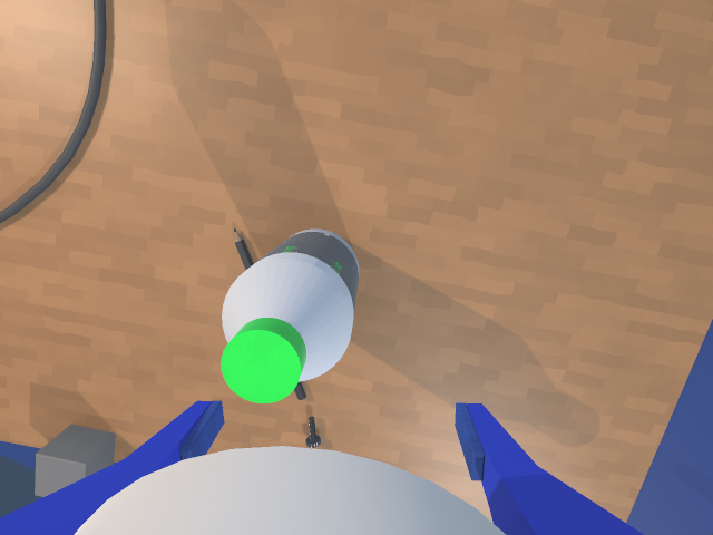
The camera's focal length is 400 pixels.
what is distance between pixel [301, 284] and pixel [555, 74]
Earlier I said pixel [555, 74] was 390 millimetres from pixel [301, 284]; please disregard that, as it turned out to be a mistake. The vector from pixel [301, 284] to pixel [555, 74] has a length of 220 millimetres.
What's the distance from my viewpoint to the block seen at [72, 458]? The camera is separated from the block seen at [72, 458] by 300 millimetres.
